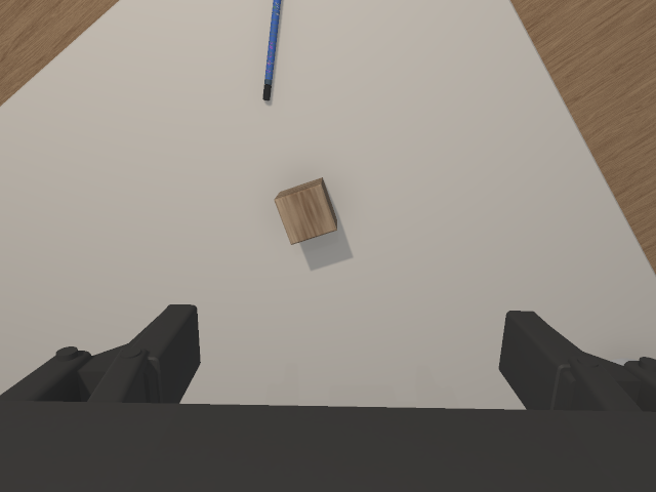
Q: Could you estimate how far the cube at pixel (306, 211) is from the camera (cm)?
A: 40.6cm
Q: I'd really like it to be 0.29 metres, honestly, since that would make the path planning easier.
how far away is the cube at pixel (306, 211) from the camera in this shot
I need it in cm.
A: 40.6cm
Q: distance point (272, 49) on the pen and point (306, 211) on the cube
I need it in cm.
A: 15.2cm
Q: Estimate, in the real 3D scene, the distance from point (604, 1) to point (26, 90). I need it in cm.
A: 139.9cm
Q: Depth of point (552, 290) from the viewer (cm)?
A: 47.2cm
